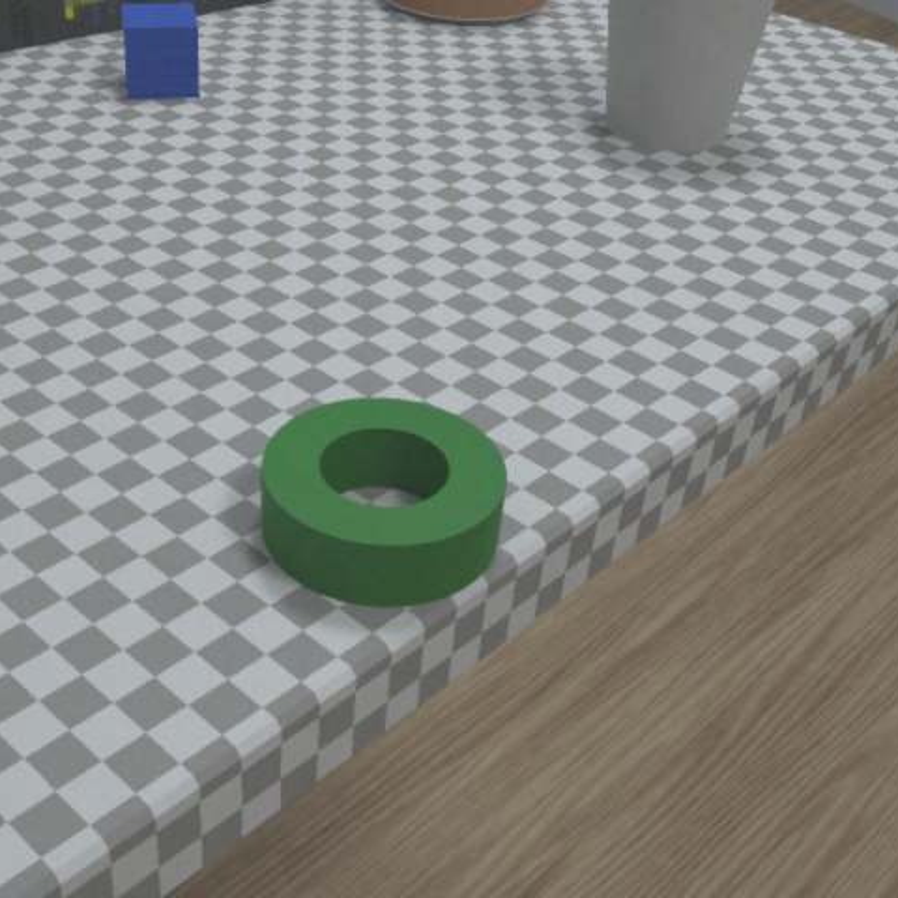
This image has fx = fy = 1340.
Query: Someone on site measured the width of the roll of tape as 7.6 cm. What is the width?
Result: 7.6 cm
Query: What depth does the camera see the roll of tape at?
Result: ~40.8 cm
